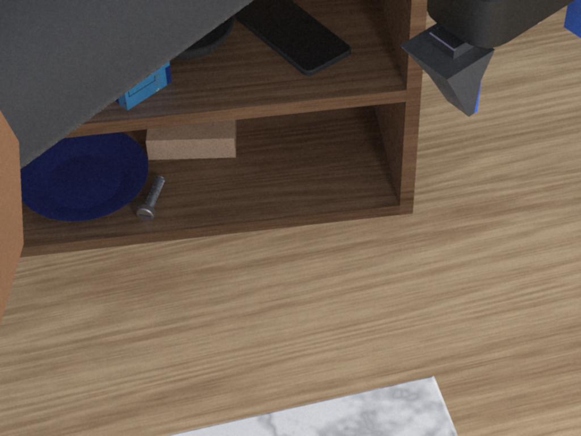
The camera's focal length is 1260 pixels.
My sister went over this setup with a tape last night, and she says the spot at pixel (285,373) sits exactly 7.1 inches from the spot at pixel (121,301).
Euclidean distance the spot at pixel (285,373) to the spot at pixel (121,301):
7.1 inches
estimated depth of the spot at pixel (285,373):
45.1 inches
